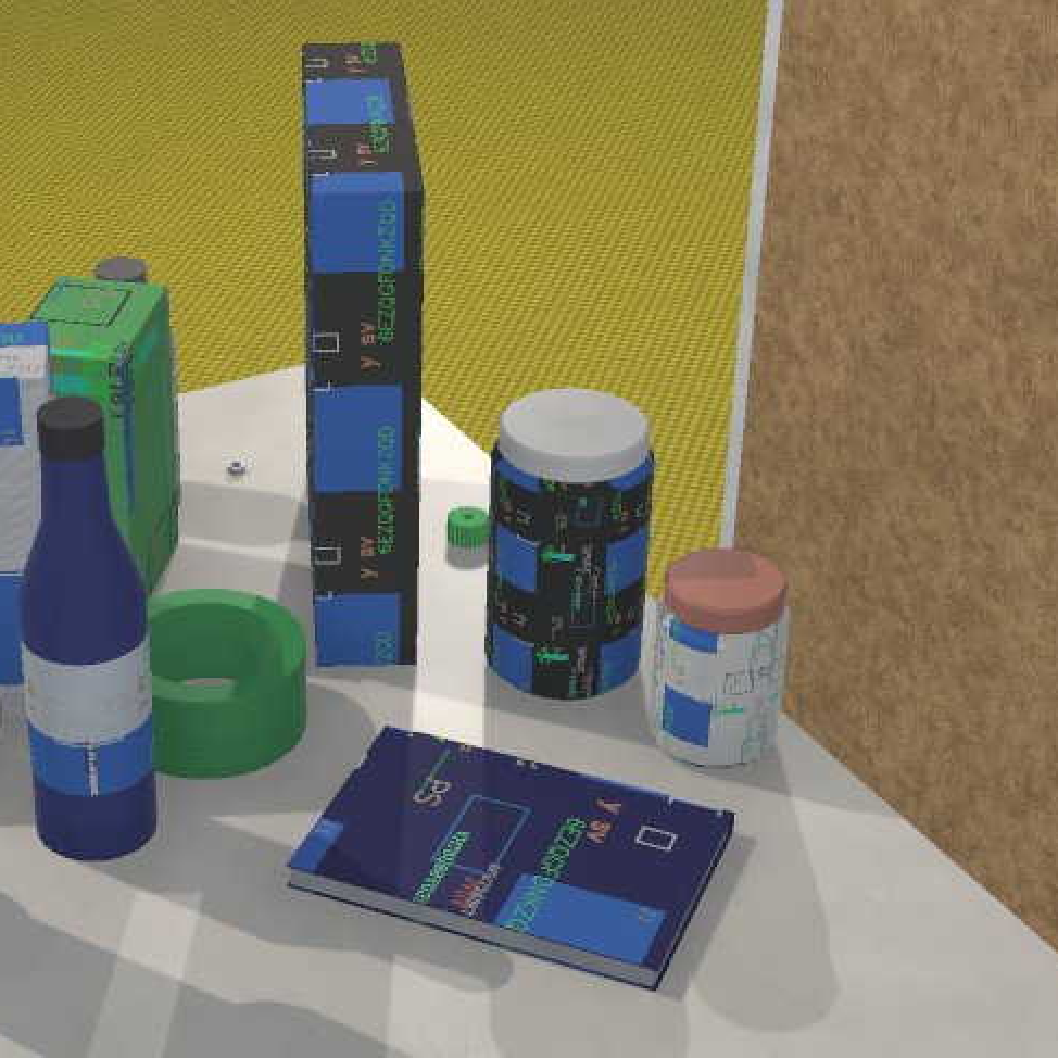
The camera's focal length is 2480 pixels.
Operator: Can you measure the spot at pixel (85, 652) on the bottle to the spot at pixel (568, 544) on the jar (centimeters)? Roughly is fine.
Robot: Approximately 27 cm.
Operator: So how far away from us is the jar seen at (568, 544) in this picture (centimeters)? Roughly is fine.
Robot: Approximately 125 cm.
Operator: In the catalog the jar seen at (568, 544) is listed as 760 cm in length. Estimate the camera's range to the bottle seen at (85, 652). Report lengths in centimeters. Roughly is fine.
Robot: Approximately 113 cm.
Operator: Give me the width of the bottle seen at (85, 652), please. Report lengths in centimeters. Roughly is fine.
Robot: Approximately 6 cm.
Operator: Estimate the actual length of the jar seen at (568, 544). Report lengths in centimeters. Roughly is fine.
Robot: Roughly 16 cm. The 760 cm figure must have the wrong number or unit.
